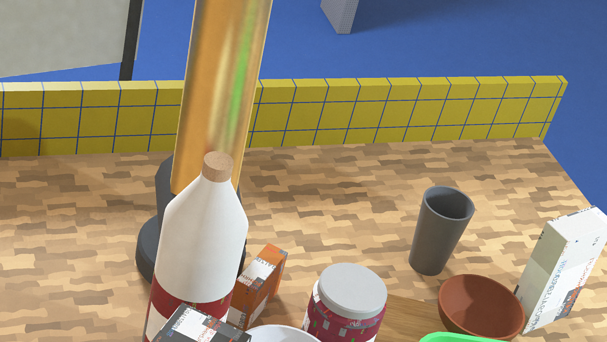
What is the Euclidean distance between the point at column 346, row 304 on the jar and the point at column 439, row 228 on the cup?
Roughly 23 centimeters.
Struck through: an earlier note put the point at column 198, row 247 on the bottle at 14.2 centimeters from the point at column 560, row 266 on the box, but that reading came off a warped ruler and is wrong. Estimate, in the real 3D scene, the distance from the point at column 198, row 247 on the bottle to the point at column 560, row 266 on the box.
Around 51.2 centimeters, point to point.
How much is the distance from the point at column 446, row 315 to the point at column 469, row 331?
Roughly 3.5 centimeters.
